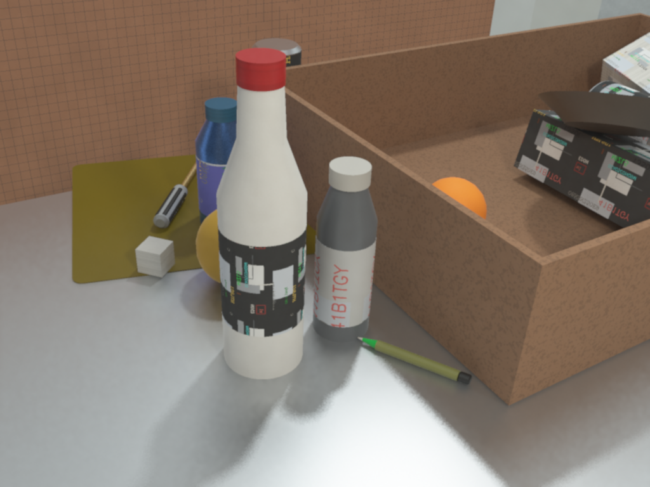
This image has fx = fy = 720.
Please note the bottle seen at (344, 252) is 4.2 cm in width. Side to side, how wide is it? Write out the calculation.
Real size ≈ 4.2 cm (given)
No estimate is needed, so the answer is 4.2 cm.
